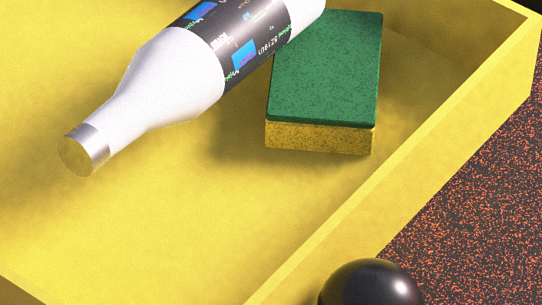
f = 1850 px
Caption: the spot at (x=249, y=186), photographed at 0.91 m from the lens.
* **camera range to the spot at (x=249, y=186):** 0.91 m
